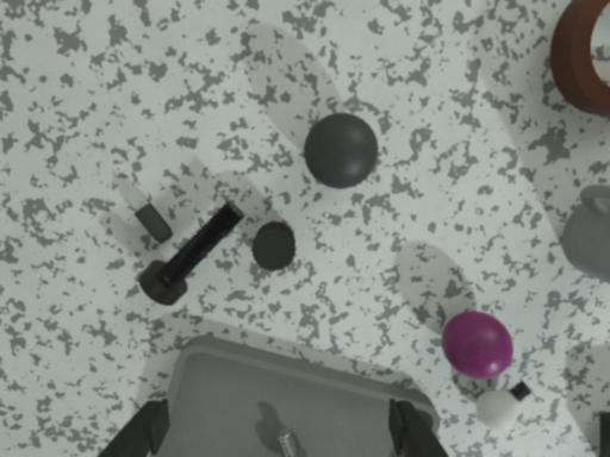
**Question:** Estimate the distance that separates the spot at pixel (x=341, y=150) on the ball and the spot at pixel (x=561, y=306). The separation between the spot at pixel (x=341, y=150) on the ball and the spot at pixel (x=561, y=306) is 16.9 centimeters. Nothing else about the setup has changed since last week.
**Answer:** 16.9 centimeters

